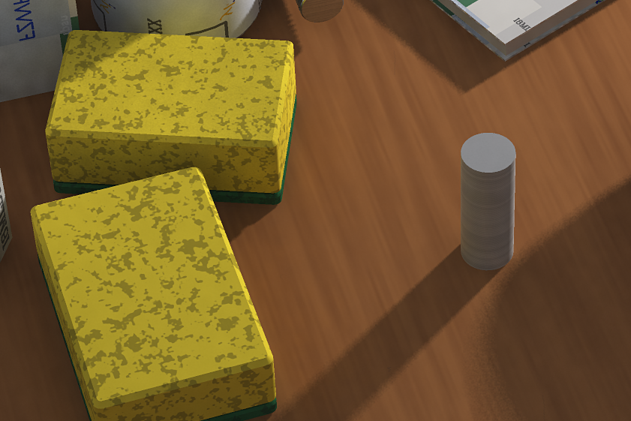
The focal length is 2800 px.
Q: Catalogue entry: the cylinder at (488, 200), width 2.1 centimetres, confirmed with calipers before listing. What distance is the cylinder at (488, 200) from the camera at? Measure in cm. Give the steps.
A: Physical span = 2.1 cm (as stated)
Opposite edges: (461, 201), (514, 201)
Span in the image = 514 - 461 = 53 px
Distance = focal length · physical span / span in the image = 2800 · 2.1 / 53 = 110.9 cm
